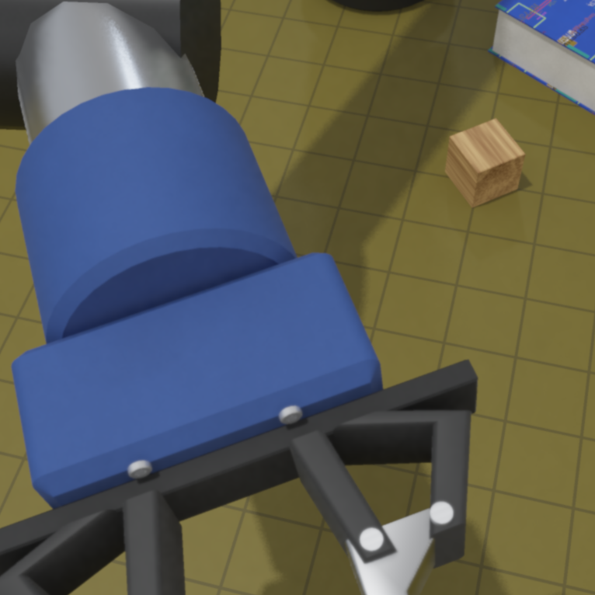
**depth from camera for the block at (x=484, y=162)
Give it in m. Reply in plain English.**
The block at (x=484, y=162) is at a depth of 0.454 m.

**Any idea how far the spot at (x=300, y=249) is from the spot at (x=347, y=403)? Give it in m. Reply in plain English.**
Going straight from the spot at (x=300, y=249) to the spot at (x=347, y=403) covers 0.261 m.

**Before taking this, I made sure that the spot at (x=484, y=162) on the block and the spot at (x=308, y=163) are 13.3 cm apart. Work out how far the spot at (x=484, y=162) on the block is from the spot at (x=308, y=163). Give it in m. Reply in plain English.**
The Euclidean distance from the spot at (x=484, y=162) on the block to the spot at (x=308, y=163) measures 0.133 m.

